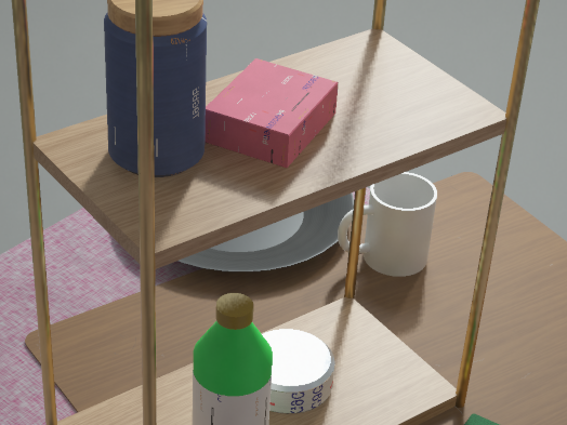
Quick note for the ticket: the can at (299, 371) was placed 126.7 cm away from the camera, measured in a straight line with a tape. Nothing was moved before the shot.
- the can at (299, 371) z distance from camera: 126.7 cm
